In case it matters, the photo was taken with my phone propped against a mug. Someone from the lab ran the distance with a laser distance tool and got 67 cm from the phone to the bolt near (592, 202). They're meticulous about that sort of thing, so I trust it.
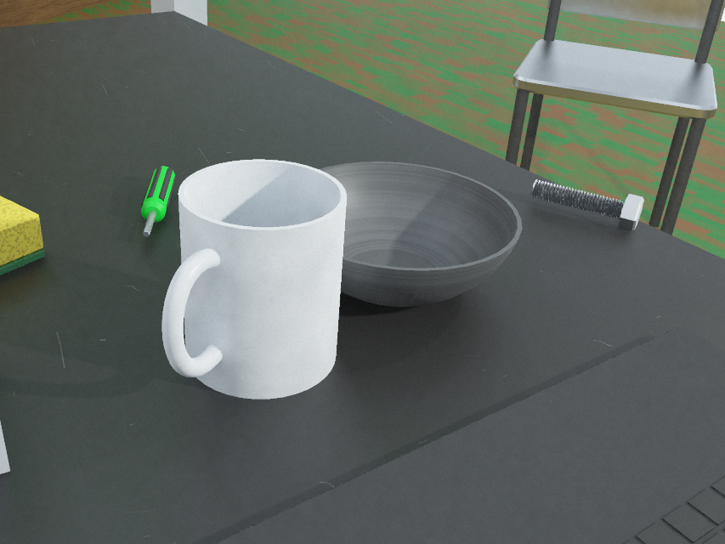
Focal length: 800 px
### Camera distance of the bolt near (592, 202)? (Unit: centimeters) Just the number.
67

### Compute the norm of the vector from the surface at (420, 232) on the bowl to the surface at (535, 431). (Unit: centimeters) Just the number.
22.4

